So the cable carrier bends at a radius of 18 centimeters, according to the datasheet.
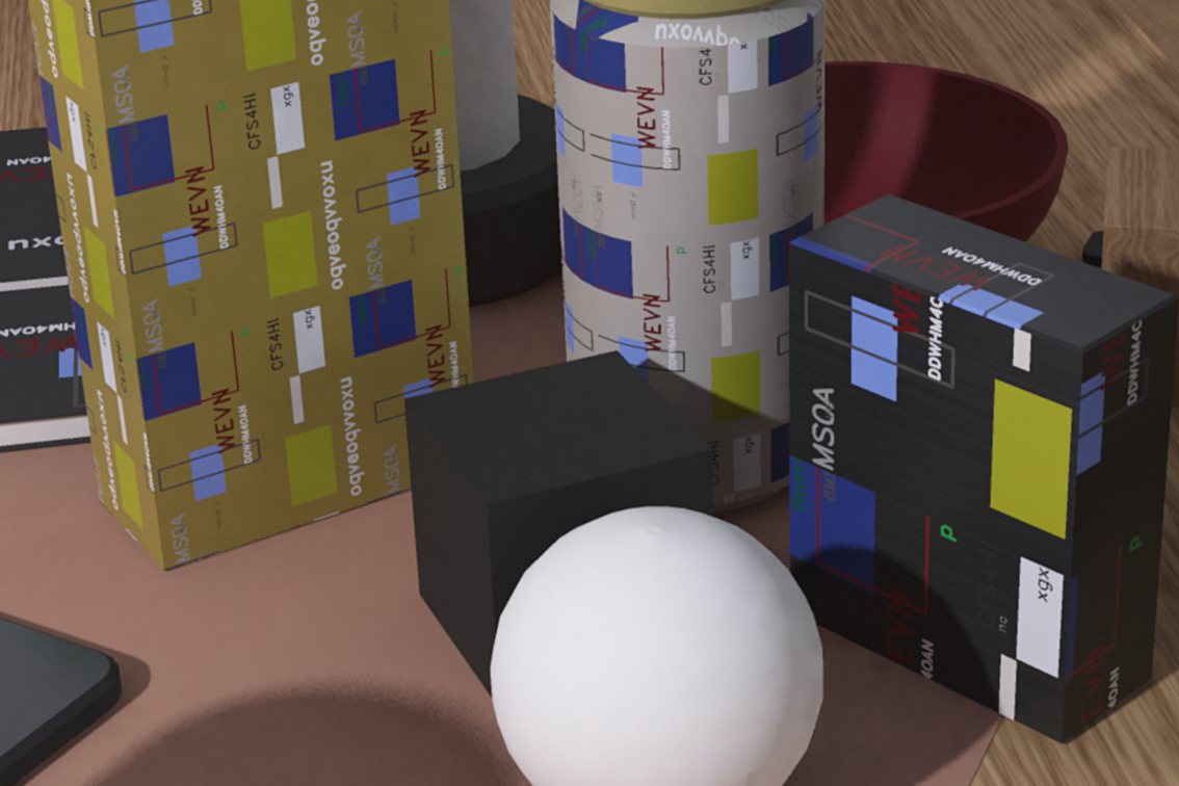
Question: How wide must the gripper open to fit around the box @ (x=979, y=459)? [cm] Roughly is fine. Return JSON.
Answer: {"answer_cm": 8}

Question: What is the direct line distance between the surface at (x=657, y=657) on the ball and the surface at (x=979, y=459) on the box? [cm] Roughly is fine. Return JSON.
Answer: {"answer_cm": 9}

